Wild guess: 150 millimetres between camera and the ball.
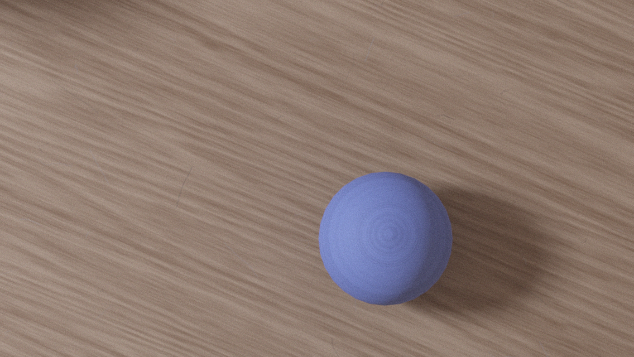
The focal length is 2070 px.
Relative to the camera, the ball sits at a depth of 740 millimetres.
